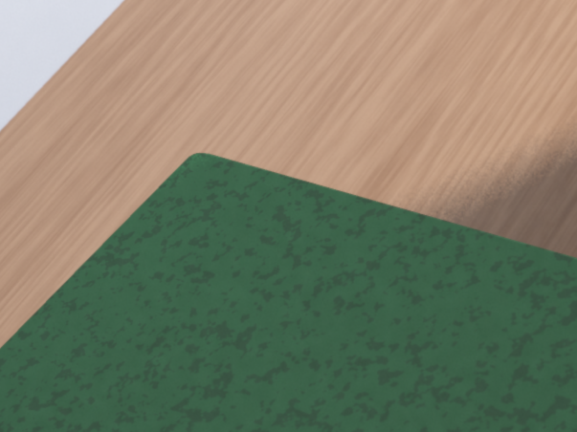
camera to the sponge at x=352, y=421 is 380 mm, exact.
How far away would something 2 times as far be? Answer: 760 mm.
